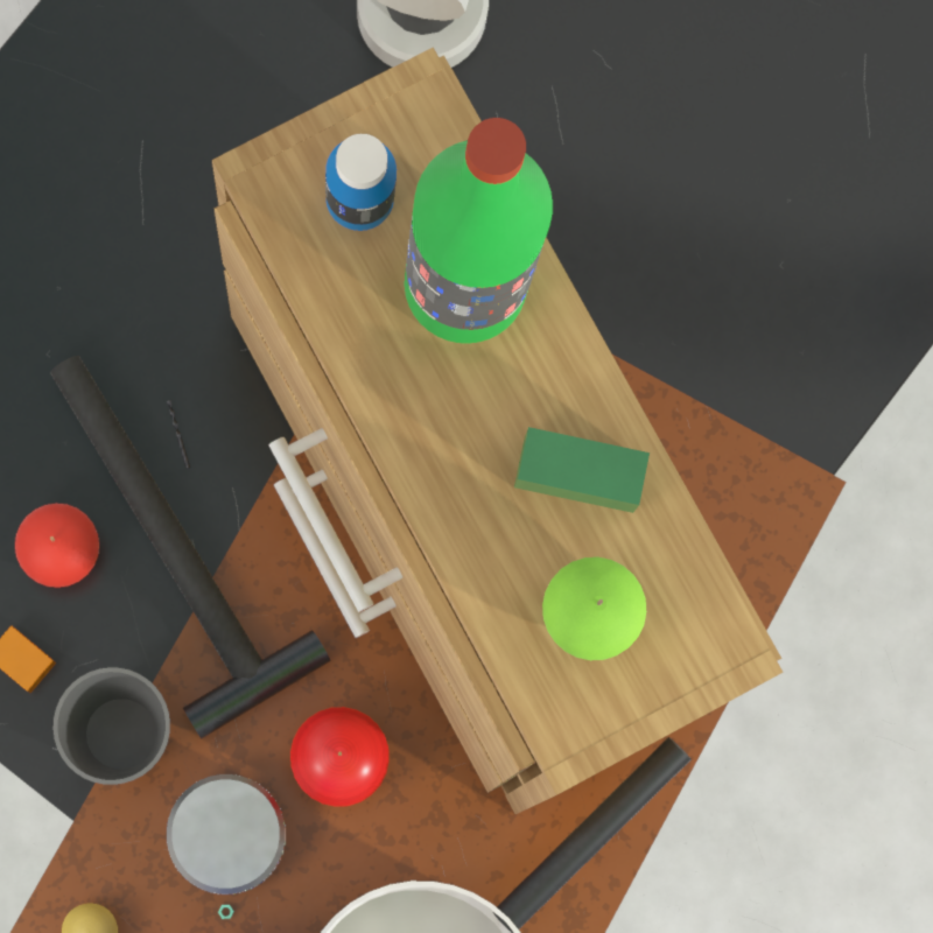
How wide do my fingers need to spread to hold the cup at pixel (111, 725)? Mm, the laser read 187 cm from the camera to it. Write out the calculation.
Depth: about 187.0 cm (your figure)
Edges: (70, 767), (152, 685)
Span in the image = sqrt((152 - 70)^2 + (767 - 685)^2) = 116 px
Focal length: about 2660 px
Physical span = depth * span in the image / focal length = 187.0 * 116 / 2660 = 8.2 cm
